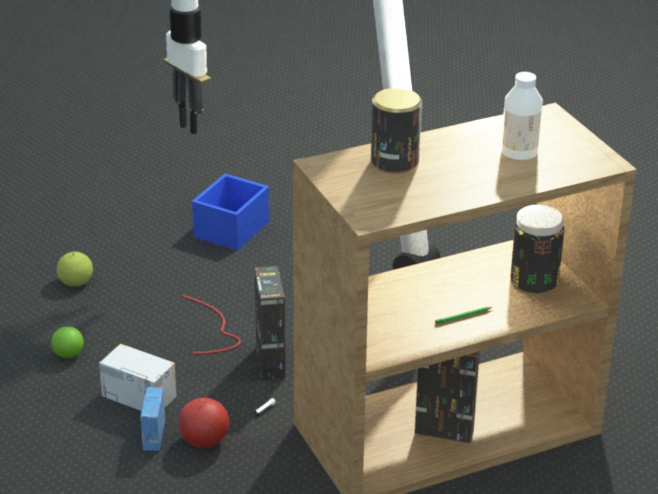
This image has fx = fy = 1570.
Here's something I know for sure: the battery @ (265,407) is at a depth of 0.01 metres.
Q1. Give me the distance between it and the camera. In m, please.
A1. Roughly 2.69 metres. The 0.01 metres figure must have the wrong number or unit.

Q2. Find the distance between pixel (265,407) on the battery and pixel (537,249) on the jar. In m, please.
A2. 0.56 metres

